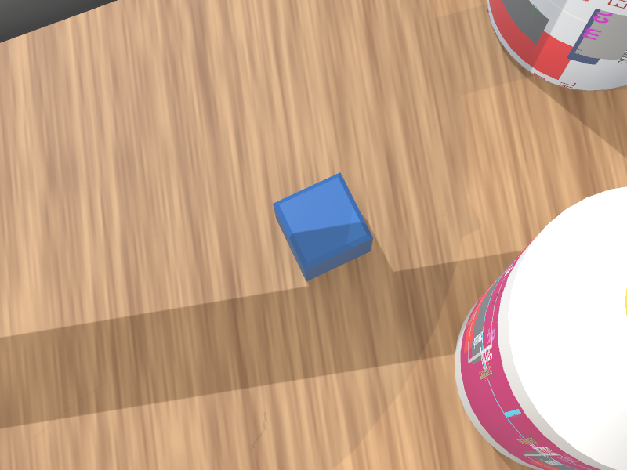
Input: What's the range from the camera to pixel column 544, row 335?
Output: Approx. 20.7 cm.
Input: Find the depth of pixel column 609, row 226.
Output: Approx. 20.7 cm.
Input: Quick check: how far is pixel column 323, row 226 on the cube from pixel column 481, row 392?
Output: Approx. 6.9 cm.
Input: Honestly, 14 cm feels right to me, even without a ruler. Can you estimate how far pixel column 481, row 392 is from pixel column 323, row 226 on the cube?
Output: Approx. 6.9 cm.
